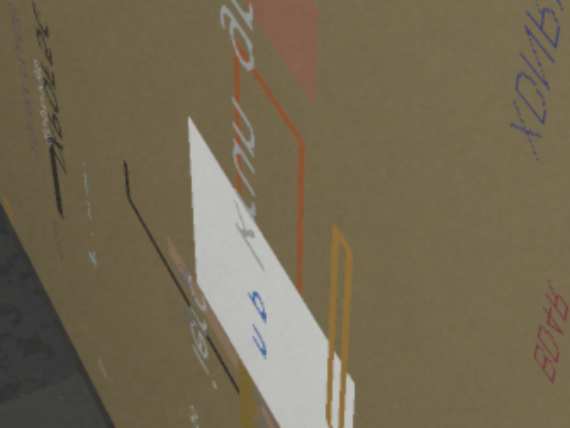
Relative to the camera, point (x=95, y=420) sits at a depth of 0.55 m.
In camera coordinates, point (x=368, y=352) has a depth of 0.25 m.
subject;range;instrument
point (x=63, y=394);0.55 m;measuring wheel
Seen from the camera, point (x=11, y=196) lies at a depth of 0.48 m.
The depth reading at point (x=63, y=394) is 0.55 m.
